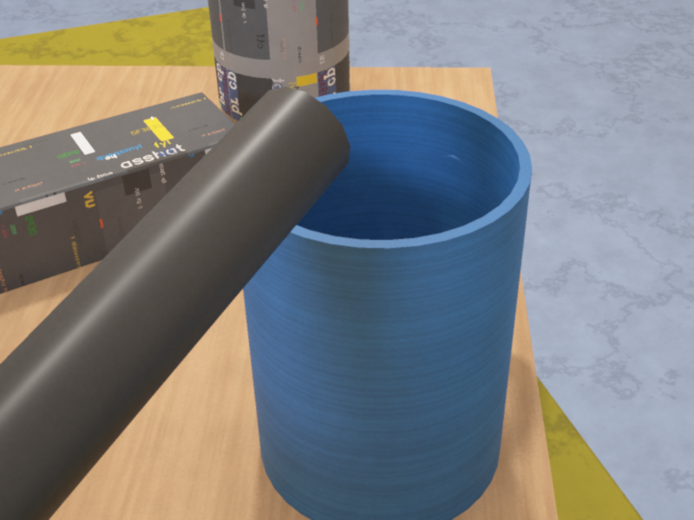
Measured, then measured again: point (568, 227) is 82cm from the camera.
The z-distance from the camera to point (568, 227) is 82cm.
